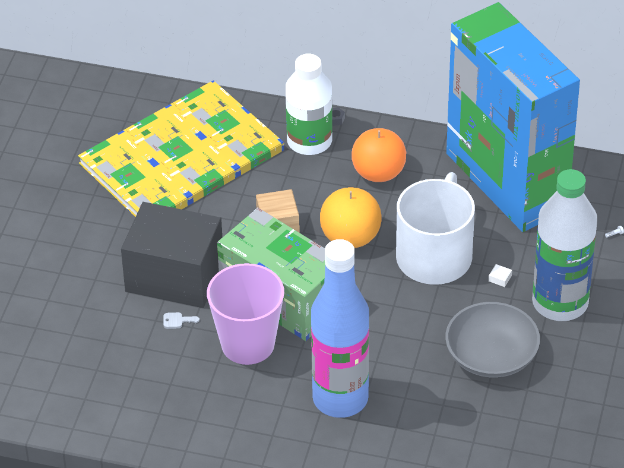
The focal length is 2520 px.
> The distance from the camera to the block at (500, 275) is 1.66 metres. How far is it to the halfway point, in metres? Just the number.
0.83
